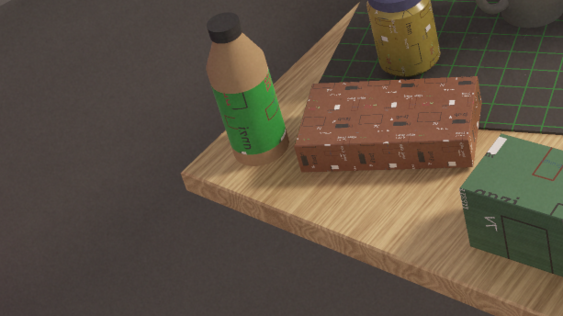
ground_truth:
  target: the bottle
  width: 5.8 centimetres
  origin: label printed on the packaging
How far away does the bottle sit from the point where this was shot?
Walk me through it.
True size = 5.8 cm (given)
Opposite edges: (215, 97), (271, 79)
Apparent size = √((271 − 215)² + (97 − 79)²) = 59 px
Focal length ≈ 1300 px
Depth = focal length × true size / apparent size = 1300 × 5.8 / 59 = 127.8 cm
